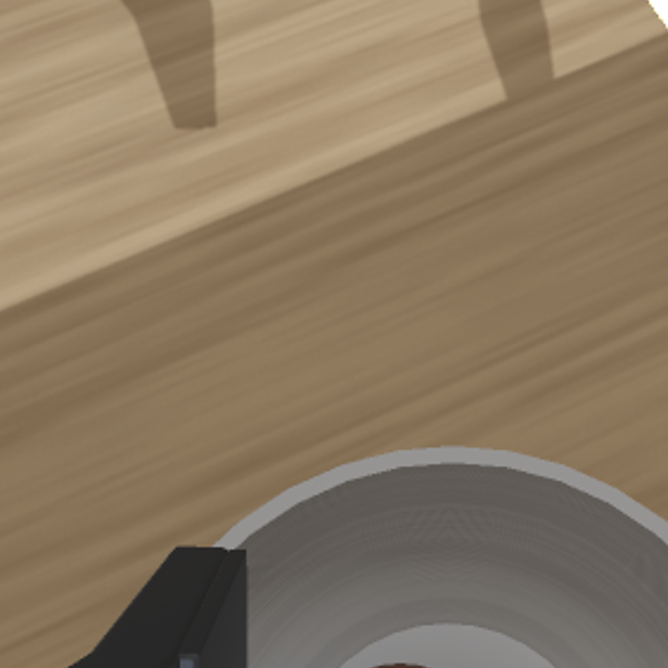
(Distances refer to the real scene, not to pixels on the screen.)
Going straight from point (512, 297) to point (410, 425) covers 1.5in.
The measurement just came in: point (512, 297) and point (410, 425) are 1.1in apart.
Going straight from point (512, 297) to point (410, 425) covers 1.1in.
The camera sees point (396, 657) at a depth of 6in.
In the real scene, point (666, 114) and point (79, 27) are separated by 4.2in, point to point.
